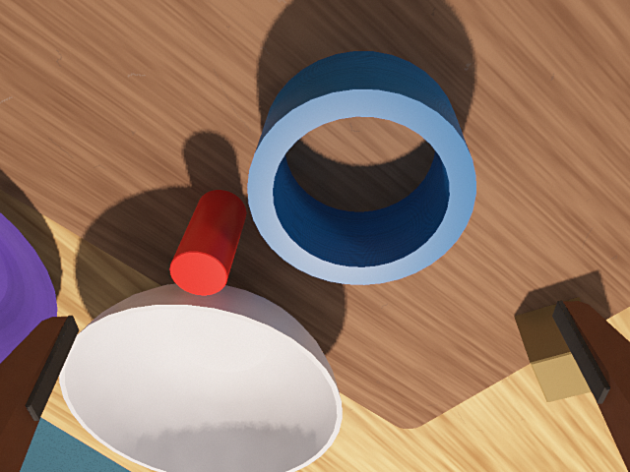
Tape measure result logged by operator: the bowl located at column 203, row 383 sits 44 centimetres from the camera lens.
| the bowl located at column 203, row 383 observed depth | 44 centimetres |
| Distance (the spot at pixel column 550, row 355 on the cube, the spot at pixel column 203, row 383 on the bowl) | 26.8 centimetres |
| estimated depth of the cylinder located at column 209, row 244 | 29.2 centimetres |
